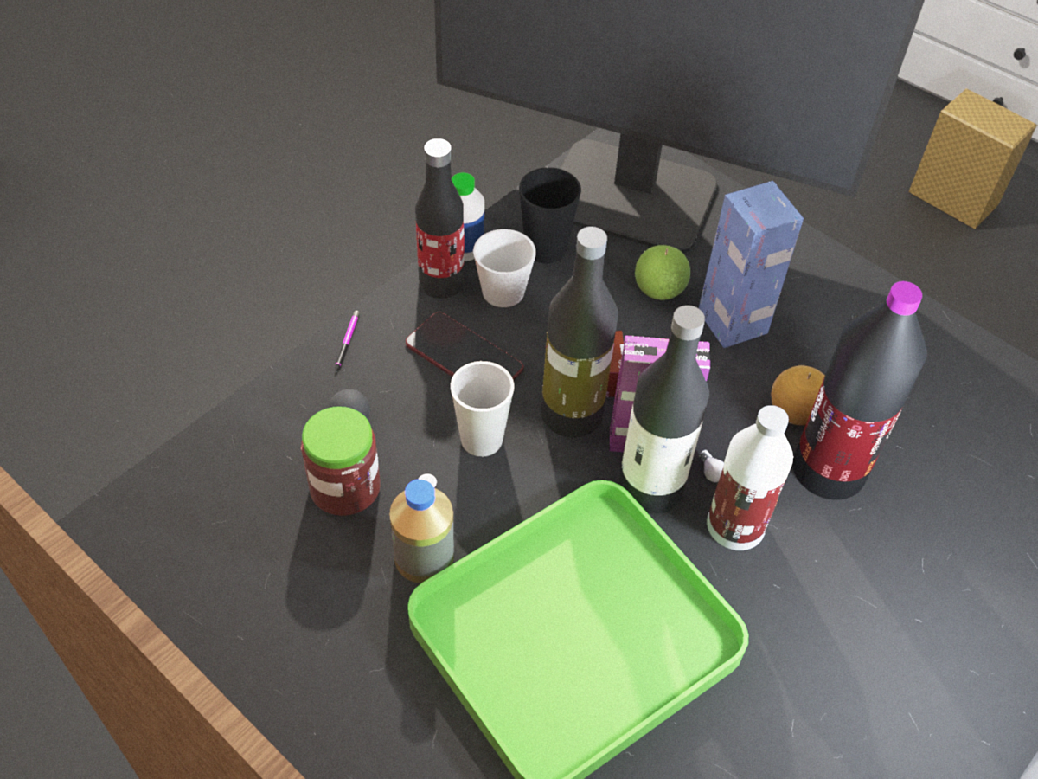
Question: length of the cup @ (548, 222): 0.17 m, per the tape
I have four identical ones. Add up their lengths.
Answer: 0.68 m

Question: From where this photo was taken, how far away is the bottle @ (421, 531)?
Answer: approximately 1.63 m

